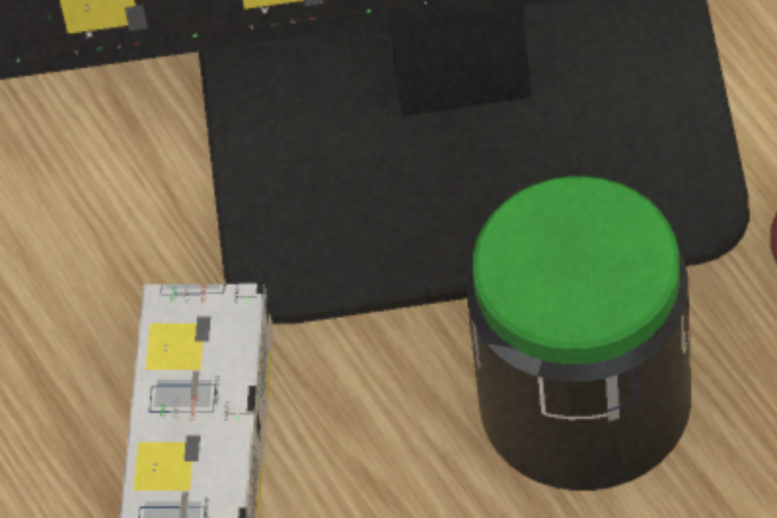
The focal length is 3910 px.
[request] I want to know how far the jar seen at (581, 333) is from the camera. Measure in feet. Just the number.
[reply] 4.8
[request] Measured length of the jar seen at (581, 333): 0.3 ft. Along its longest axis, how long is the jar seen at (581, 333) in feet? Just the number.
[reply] 0.3
